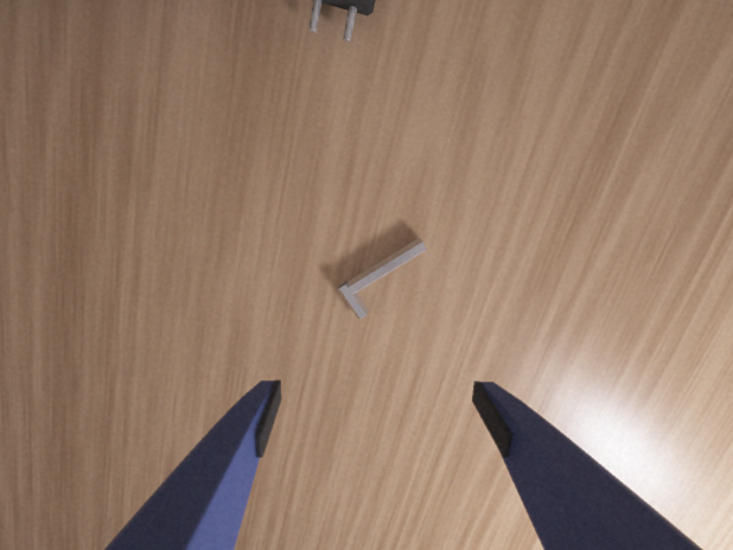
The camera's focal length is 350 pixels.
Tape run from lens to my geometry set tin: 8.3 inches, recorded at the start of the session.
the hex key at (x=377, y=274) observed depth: 9 inches
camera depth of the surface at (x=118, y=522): 11.6 inches
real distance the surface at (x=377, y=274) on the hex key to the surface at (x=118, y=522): 12.2 inches
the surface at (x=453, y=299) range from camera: 9.6 inches
